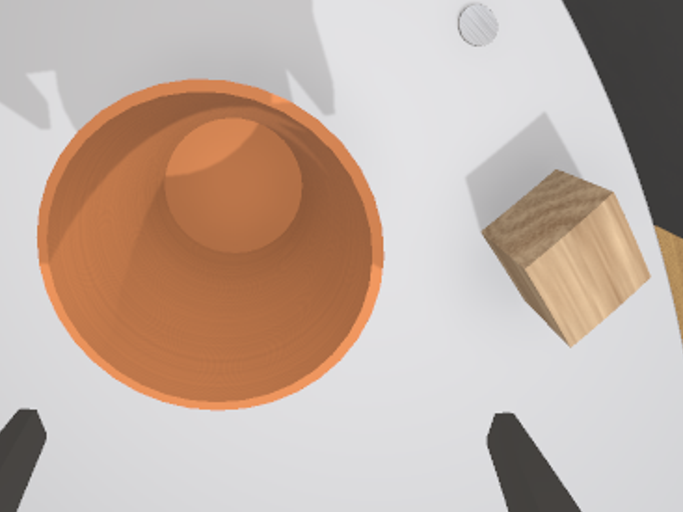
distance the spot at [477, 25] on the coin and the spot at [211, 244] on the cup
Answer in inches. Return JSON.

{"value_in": 5.8}

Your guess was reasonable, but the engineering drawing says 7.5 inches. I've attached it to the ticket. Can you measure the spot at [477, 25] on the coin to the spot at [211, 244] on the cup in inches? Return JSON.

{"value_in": 7.5}

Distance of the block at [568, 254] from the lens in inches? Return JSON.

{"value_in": 9.6}

